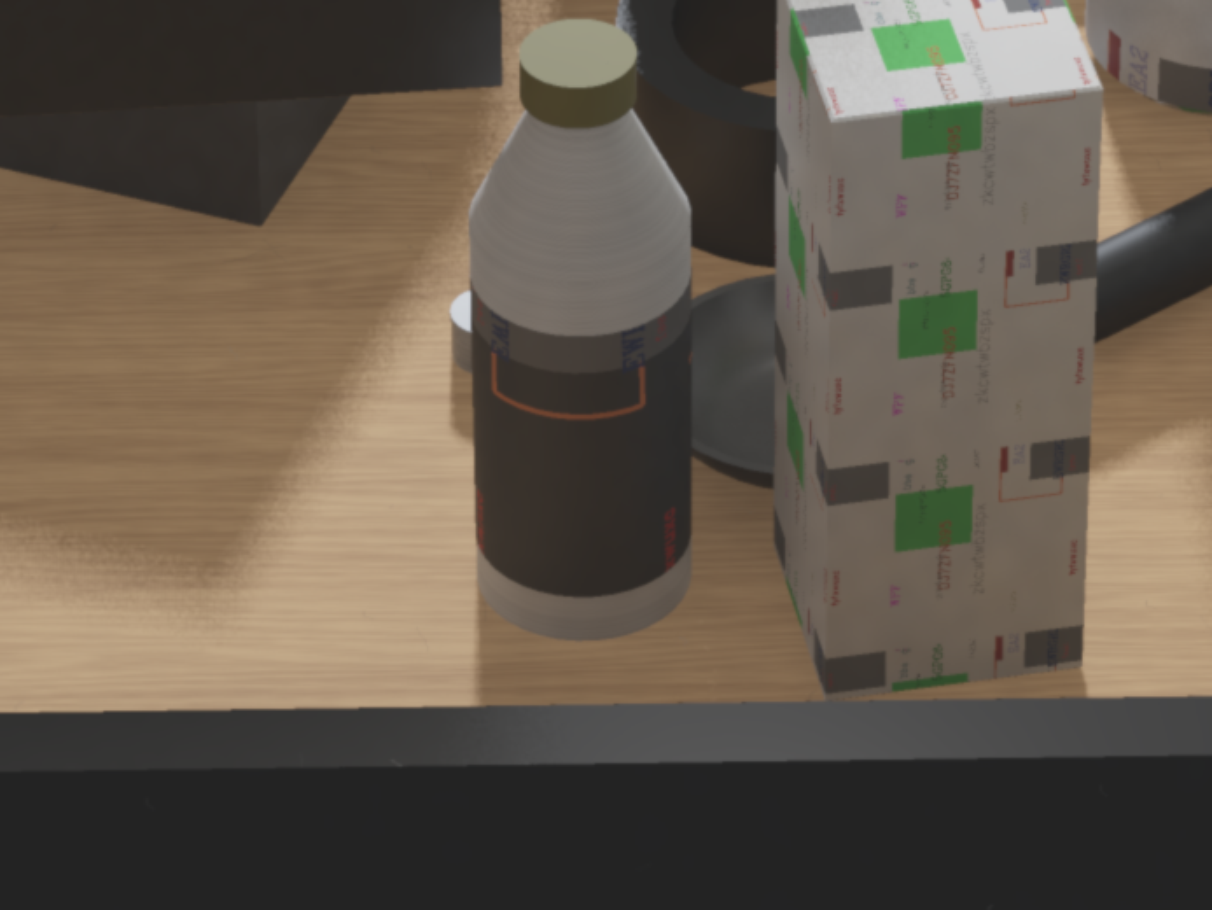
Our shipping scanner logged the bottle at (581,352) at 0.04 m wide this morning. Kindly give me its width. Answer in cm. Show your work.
Actual span ≈ 4.0 cm (as stated)
There's nothing to calculate: the width is 4.0 cm.
